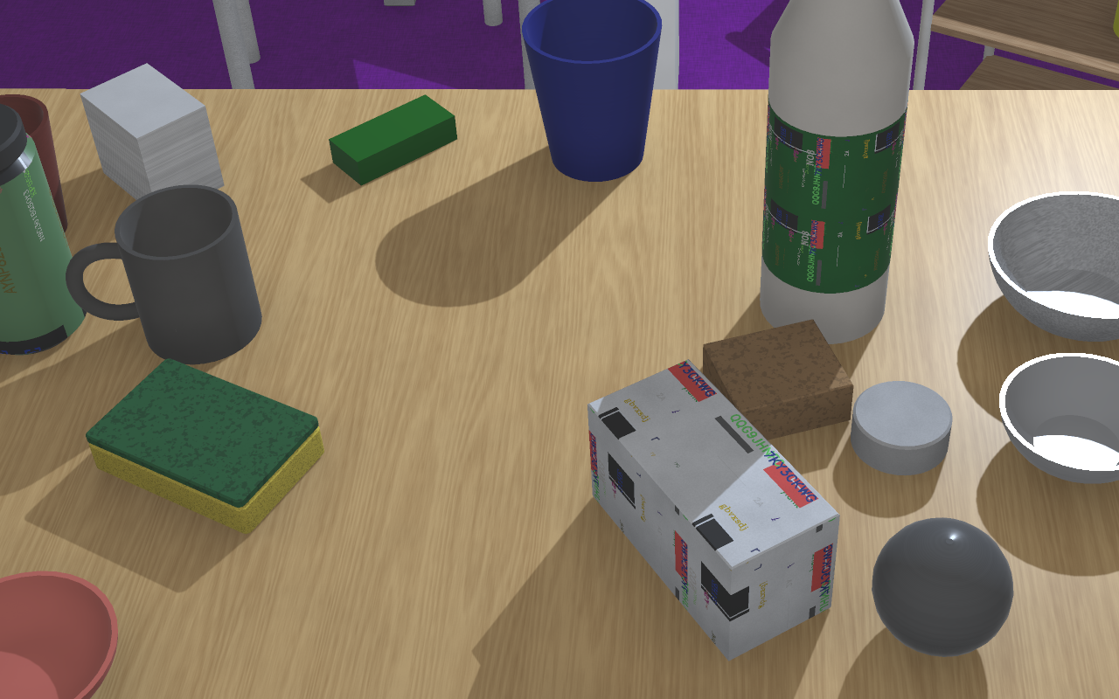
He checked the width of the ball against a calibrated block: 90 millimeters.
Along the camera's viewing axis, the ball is 1034 millimeters out.
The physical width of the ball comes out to 90 millimeters.
